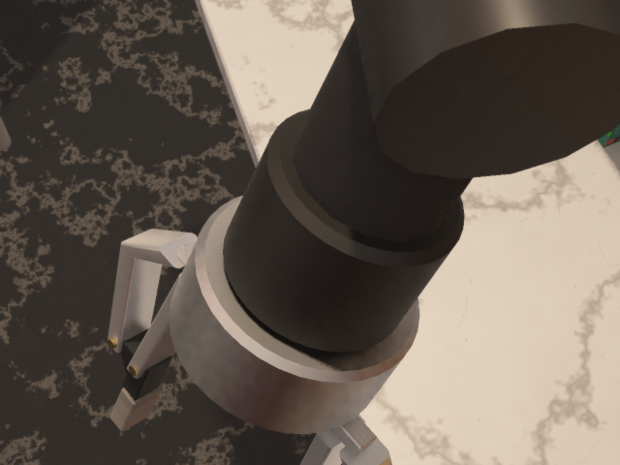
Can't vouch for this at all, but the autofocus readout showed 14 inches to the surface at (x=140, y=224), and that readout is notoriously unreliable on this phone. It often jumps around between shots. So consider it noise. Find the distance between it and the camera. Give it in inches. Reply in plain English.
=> Its depth is about 62.7 inches.
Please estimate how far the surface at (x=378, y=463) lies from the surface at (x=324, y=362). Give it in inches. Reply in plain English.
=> Straight line: 2.2 inches.
